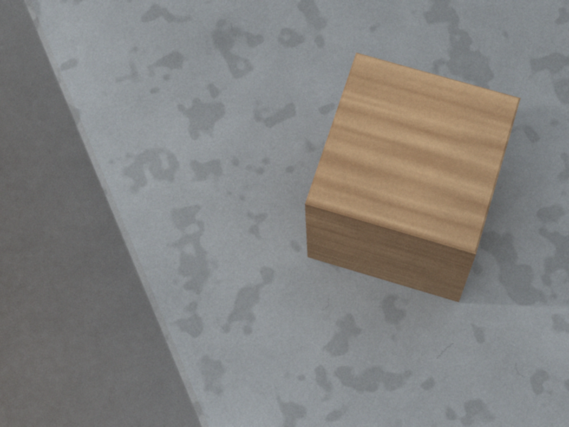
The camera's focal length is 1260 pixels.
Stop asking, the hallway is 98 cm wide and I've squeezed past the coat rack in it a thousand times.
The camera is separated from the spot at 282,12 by 40.4 cm.
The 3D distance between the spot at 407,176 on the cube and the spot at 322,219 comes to 2.6 cm.
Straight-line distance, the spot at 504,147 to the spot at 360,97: 4.1 cm.
